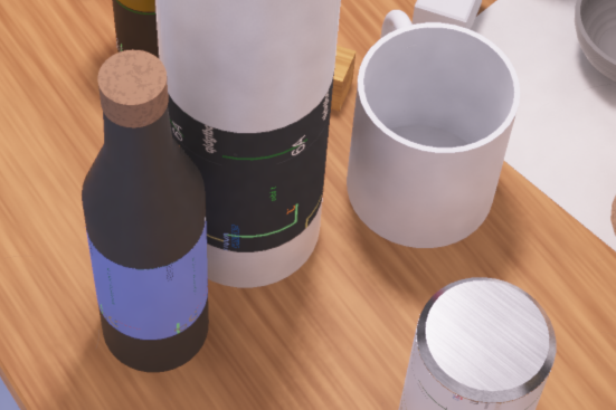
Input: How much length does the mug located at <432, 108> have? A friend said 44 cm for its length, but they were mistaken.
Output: around 13.1 cm
